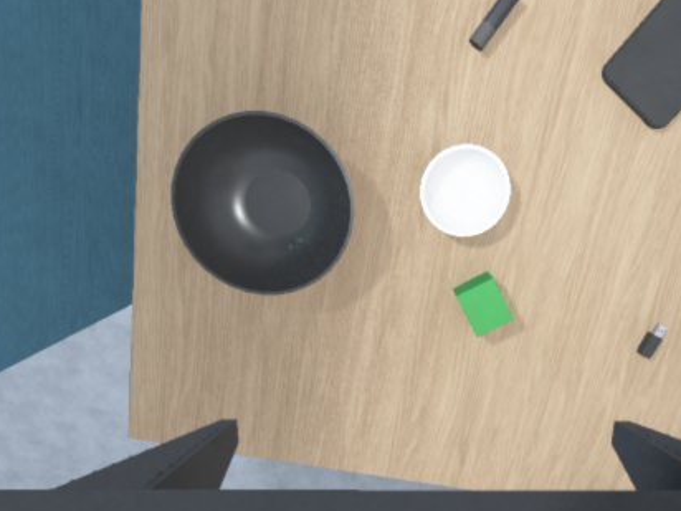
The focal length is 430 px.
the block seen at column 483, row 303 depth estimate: 0.378 metres
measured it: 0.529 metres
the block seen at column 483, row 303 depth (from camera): 0.529 metres
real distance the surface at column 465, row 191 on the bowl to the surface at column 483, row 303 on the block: 0.146 metres
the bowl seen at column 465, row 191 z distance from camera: 0.539 metres
